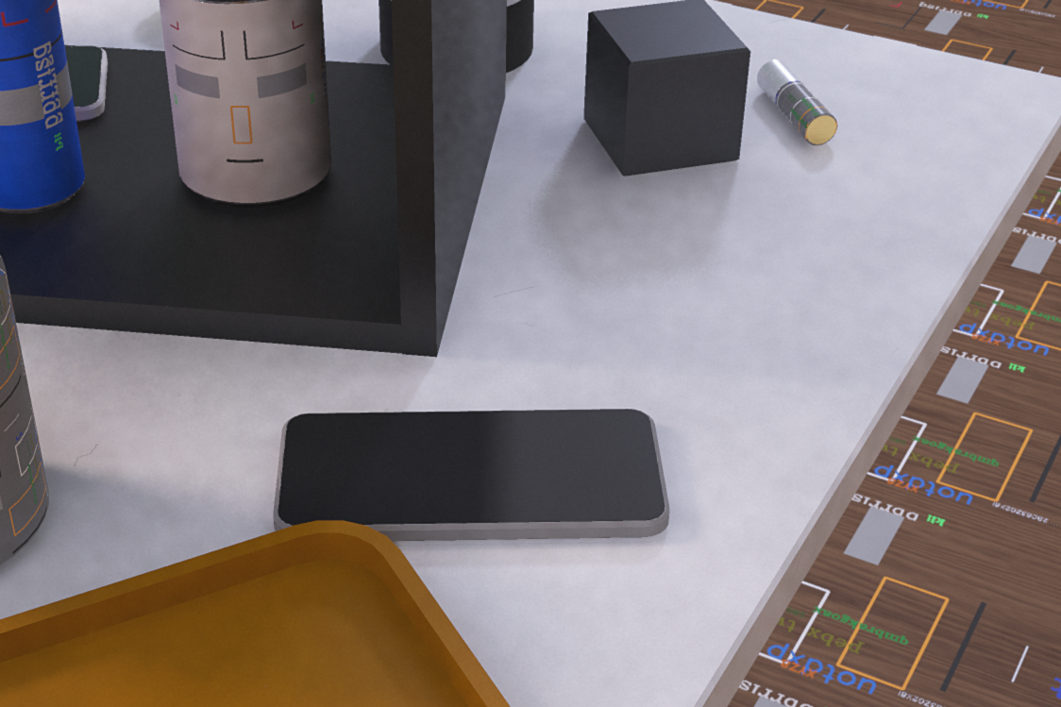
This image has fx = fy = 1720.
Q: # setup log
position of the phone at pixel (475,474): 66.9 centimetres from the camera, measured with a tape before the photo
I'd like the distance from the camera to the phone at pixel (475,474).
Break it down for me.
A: Depth: about 66.9 cm (given)
There's nothing to calculate: the depth is 66.9 cm.
